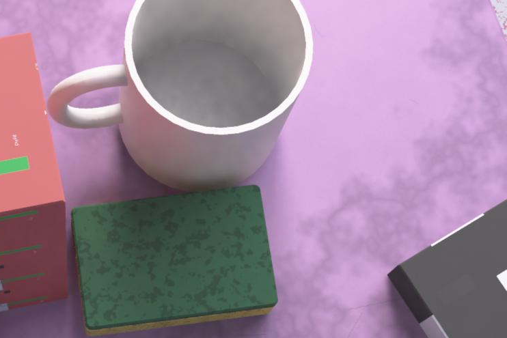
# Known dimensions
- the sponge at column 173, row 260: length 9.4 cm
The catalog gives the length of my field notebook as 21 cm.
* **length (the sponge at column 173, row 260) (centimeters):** 9.4
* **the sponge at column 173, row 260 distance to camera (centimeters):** 69
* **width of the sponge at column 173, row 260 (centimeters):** 6.4
